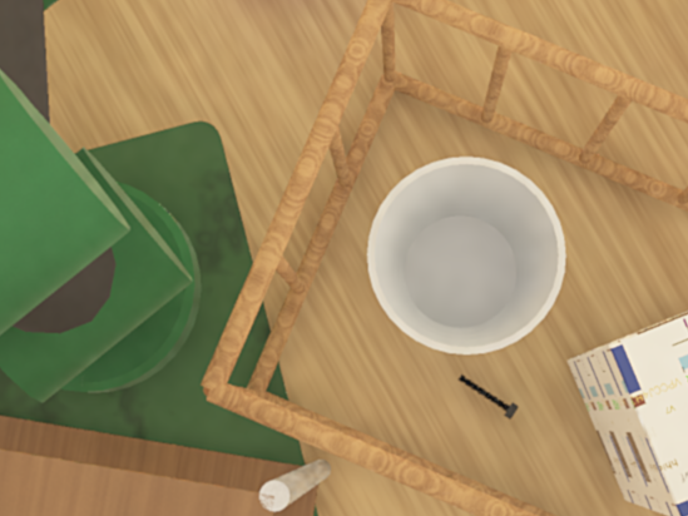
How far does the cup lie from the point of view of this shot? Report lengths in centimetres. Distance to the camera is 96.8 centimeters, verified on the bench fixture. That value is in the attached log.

96.8 centimeters.

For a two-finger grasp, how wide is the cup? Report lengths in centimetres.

9.3 centimeters.

